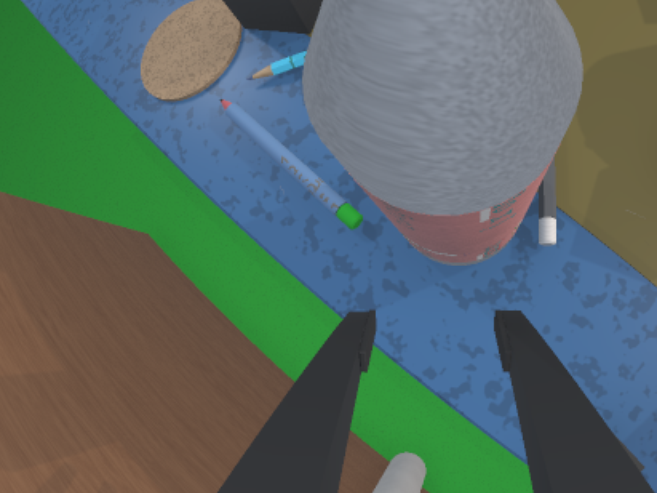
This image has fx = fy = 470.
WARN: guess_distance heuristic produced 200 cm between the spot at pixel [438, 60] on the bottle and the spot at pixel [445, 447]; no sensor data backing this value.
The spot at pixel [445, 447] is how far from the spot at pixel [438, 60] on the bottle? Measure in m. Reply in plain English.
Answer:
~1.085m
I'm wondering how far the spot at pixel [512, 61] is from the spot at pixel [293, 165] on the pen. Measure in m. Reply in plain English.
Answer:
I'd say 0.201m.
